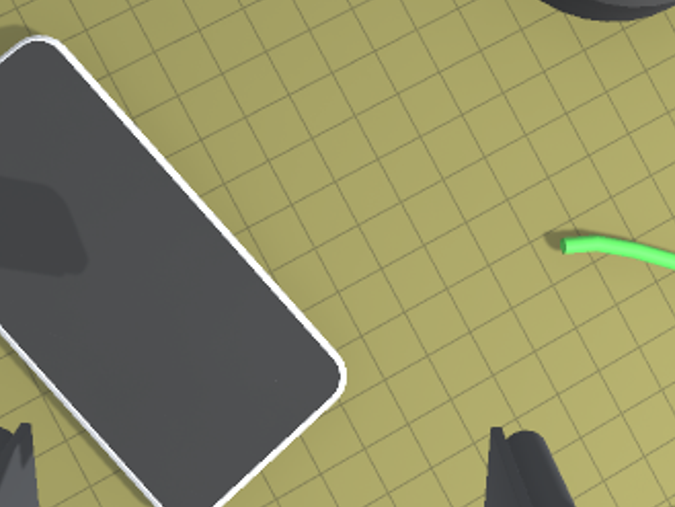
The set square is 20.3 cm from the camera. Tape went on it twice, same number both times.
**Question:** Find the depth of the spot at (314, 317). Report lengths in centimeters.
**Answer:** 25.8 cm

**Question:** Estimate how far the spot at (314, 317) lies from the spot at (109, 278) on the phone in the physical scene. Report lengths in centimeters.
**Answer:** 6.3 cm

